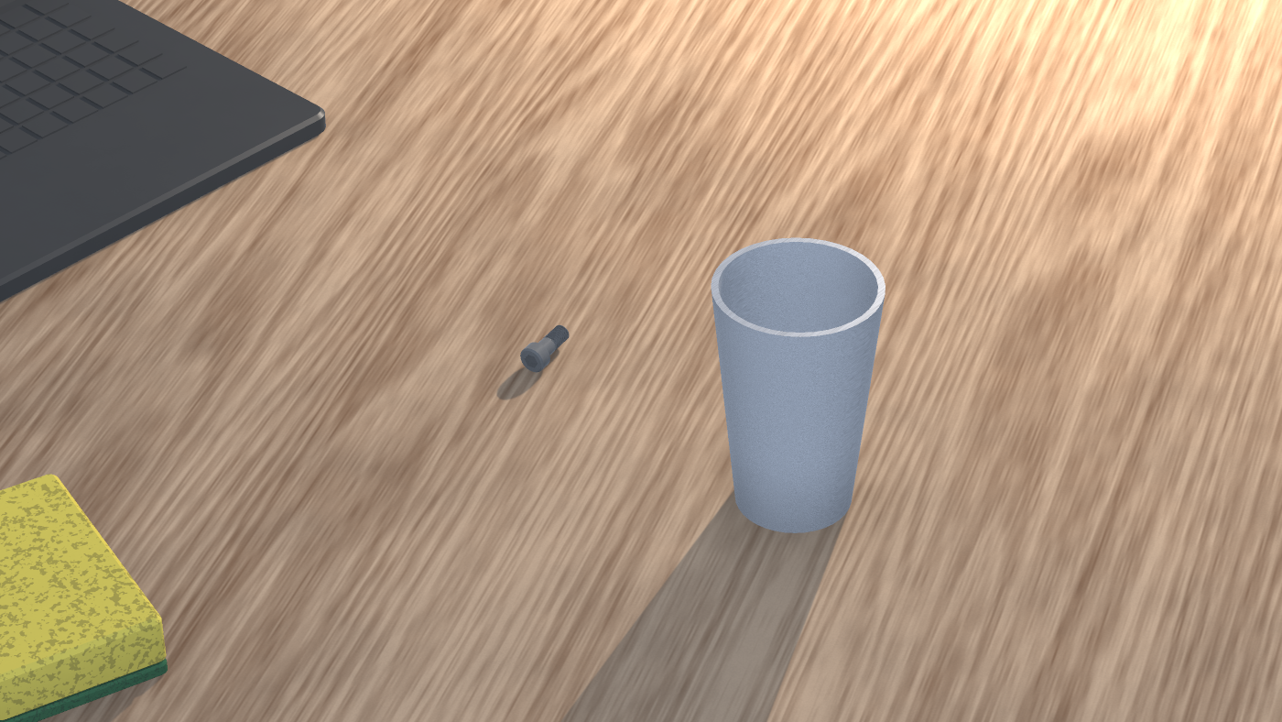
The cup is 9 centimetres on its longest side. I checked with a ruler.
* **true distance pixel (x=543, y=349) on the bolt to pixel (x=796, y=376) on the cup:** 13 centimetres
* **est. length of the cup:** 9 centimetres
